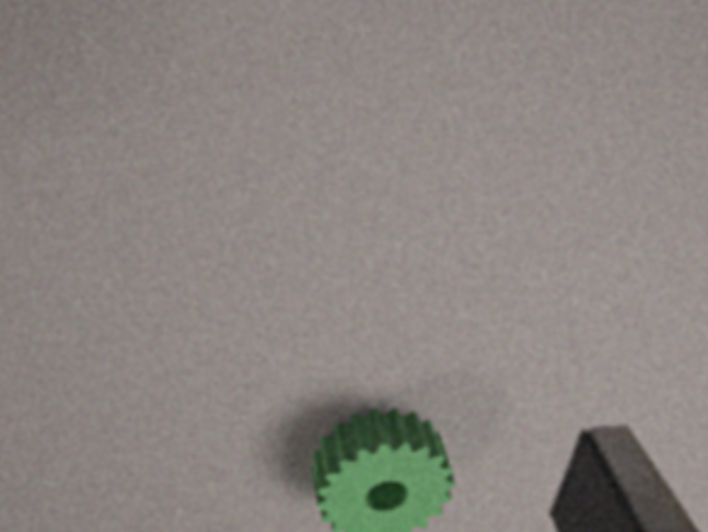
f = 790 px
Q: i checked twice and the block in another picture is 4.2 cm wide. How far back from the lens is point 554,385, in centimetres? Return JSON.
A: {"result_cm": 25.3}
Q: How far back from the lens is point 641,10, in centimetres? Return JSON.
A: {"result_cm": 19.7}
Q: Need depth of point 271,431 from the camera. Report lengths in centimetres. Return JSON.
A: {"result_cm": 24.4}
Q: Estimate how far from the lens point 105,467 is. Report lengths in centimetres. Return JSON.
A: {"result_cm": 24.2}
